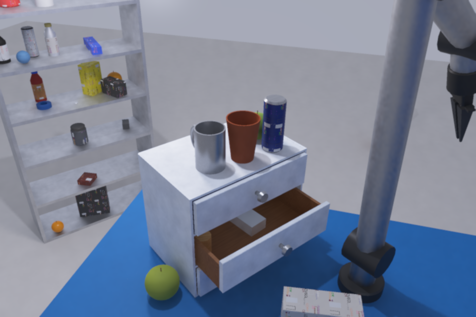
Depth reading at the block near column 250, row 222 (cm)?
104.1 centimeters
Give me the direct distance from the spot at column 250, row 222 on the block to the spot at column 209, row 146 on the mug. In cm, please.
25.4 centimeters
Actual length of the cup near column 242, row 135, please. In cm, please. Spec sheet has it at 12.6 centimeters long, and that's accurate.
12.6 centimeters
